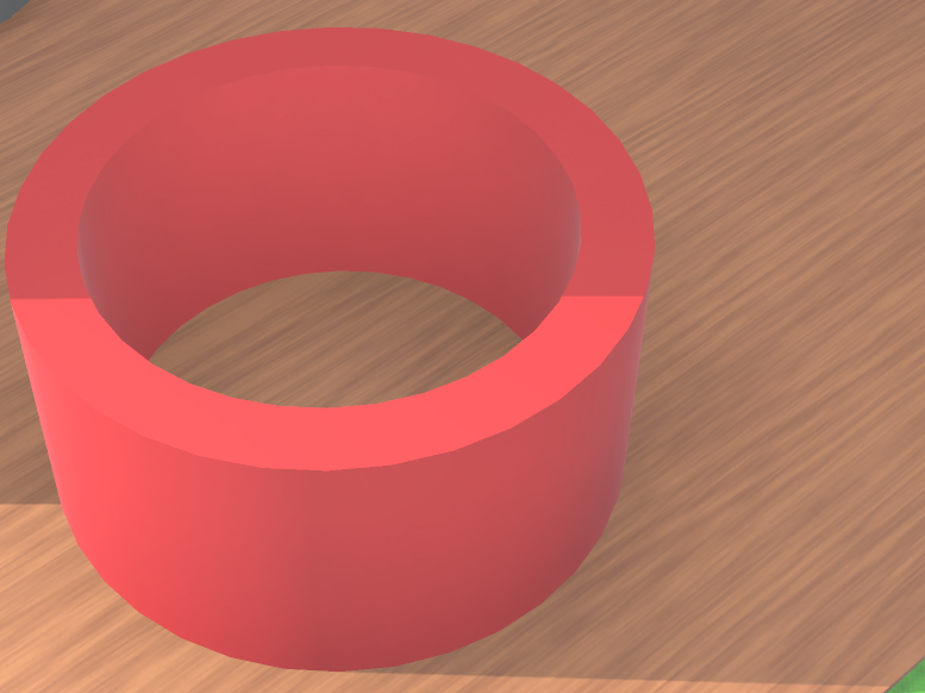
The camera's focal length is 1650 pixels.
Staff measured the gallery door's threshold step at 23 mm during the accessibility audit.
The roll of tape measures 92 mm across.
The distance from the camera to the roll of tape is 217 mm.
